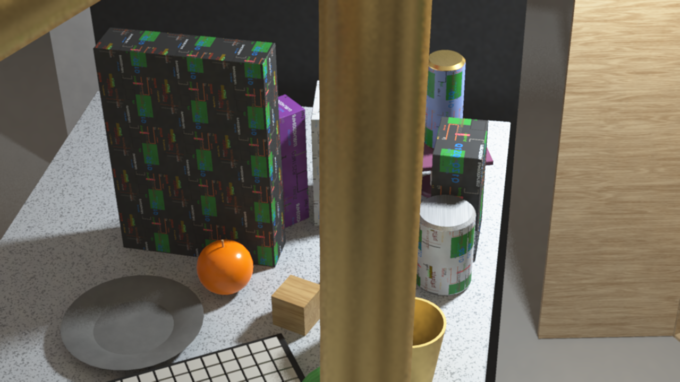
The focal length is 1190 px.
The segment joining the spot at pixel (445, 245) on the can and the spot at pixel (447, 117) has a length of 19 centimetres.
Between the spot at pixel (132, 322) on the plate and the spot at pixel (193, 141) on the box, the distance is 24 centimetres.
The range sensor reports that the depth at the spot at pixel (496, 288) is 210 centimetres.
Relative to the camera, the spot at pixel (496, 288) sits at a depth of 210 centimetres.
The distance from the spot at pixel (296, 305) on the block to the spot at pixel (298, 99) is 58 centimetres.
